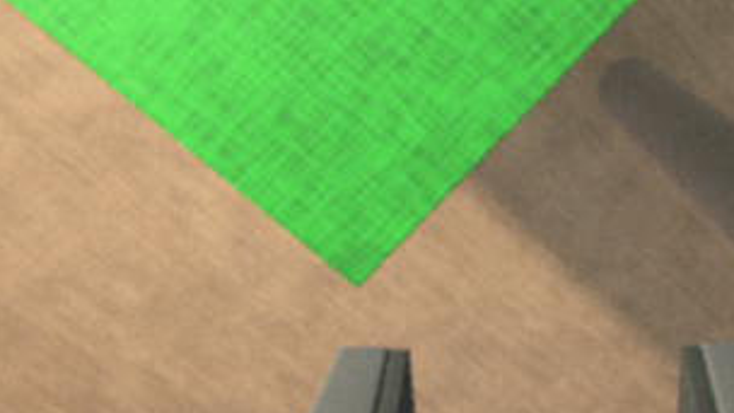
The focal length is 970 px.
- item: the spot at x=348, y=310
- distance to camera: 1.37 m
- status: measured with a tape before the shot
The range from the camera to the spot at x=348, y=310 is 1.37 m.
